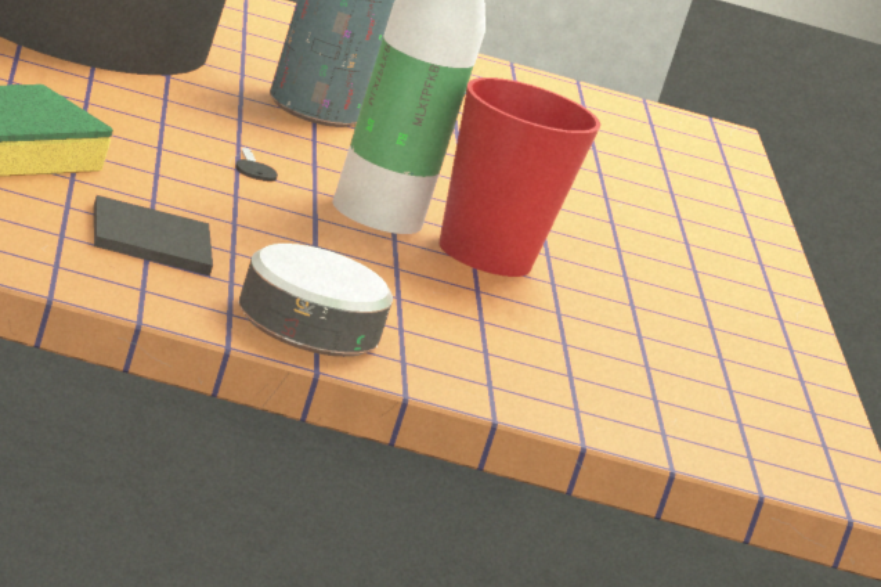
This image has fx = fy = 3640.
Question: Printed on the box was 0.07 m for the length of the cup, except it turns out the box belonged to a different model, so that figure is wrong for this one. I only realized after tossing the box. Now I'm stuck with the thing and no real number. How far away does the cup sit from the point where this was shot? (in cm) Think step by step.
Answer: Actual size ≈ 12.7 cm
Edges: (491, 273), (538, 88)
Apparent size = √((538 − 491)² + (273 − 88)²) = 191 px
Distance = focal length × actual size / apparent size = 3640 × 12.7 / 191 = 242.0 cm
